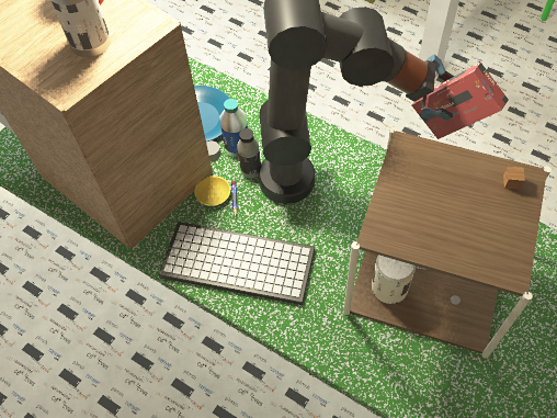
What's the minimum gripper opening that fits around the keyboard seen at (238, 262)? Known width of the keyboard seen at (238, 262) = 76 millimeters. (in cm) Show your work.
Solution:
True size = 7.6 cm (given)
So the width is 7.6 cm.
